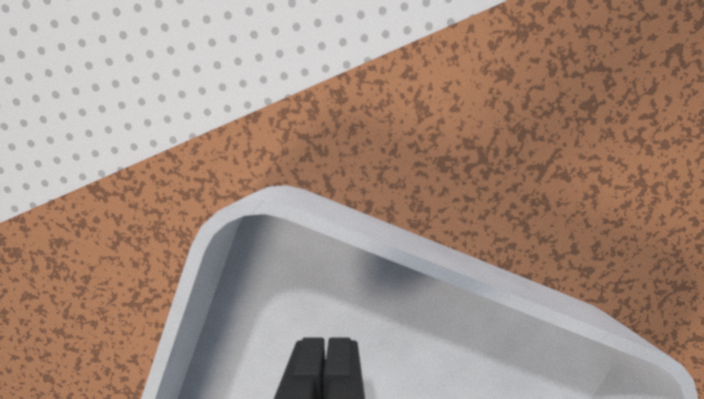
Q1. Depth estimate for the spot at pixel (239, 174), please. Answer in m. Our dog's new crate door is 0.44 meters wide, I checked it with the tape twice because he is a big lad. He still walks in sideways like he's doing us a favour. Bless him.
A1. around 0.131 meters

